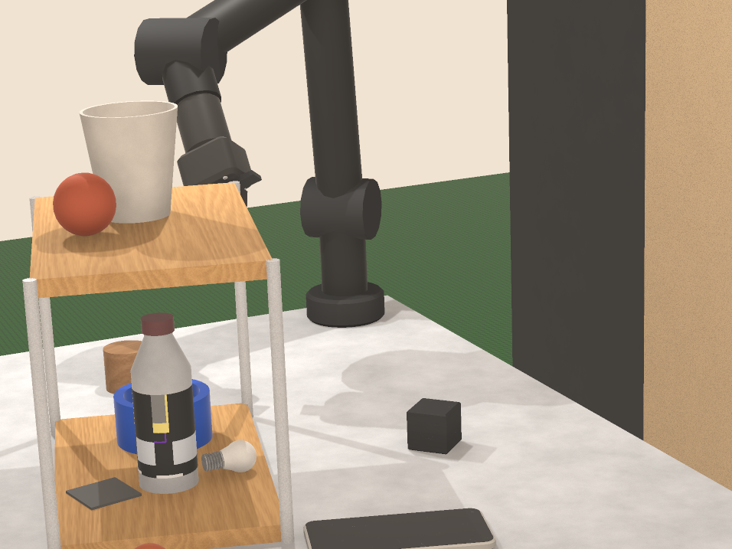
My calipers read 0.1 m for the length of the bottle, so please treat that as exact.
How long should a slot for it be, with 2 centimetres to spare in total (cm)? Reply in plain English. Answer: Going by the figure you gave, it's 12 centimetres.
